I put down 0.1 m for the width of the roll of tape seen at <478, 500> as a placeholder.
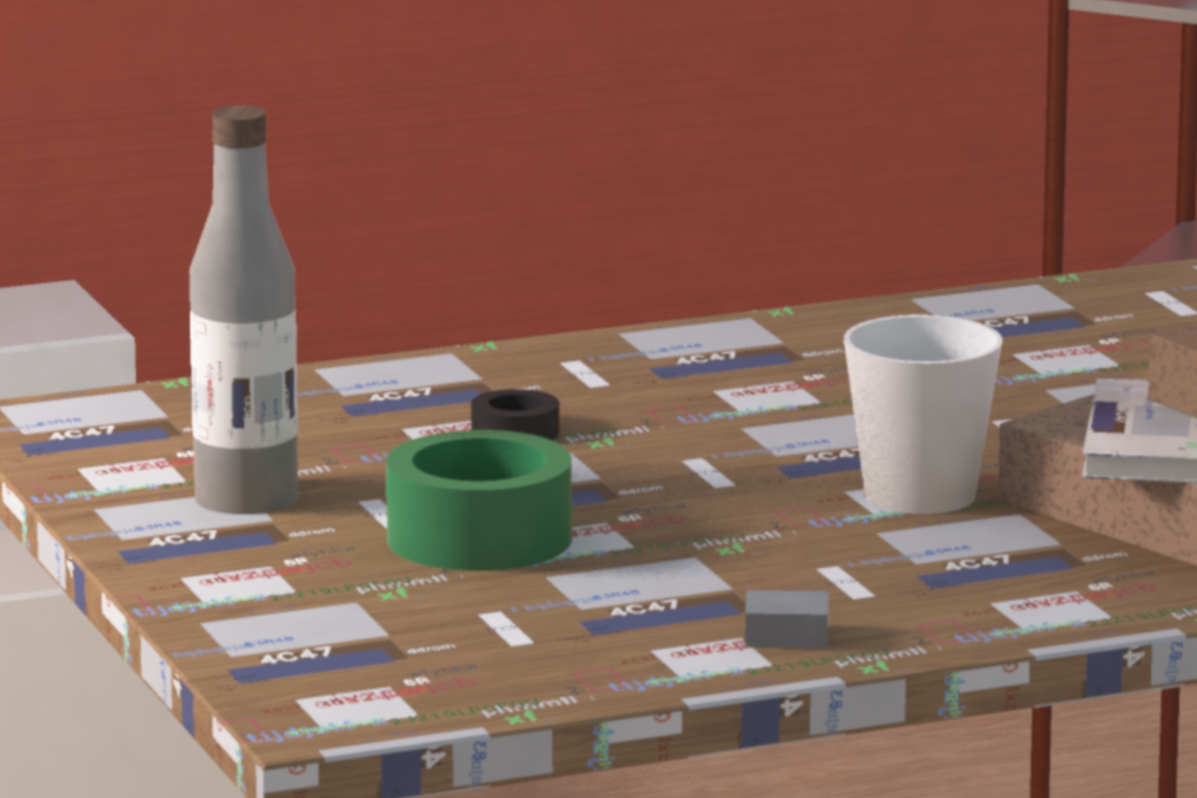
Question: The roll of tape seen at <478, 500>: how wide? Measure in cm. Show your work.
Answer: Depth ≈ 333.1 cm
Endpoints: (387, 500), (571, 500)
Size in the image = 571 − 387 = 184 px
Focal length ≈ 5930 px
Actual size = depth × size in the image / focal length = 333.1 × 184 / 5930 = 10.3 cm
